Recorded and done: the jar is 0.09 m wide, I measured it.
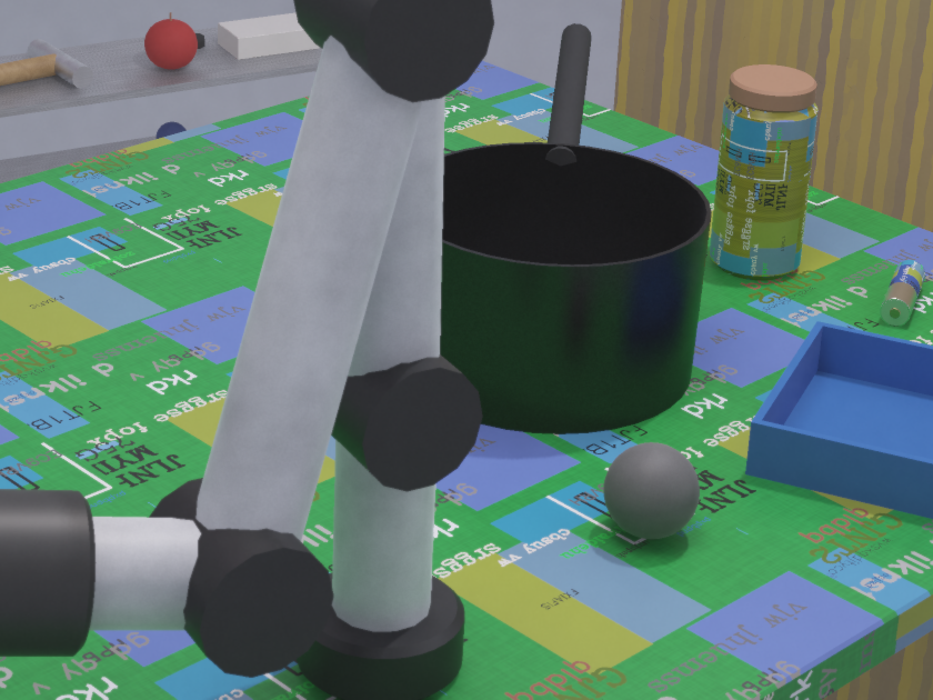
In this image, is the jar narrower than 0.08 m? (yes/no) No
